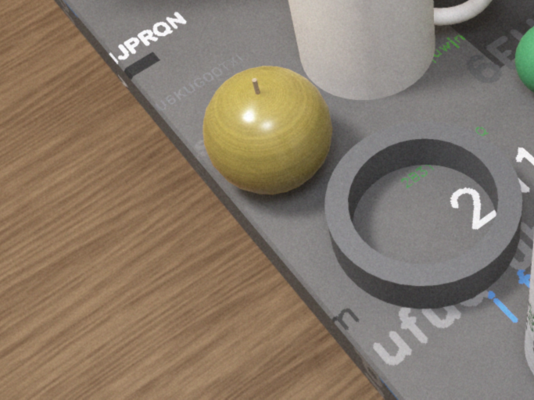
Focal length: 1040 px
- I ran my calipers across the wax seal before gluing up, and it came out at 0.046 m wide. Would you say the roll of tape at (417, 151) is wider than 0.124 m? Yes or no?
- no
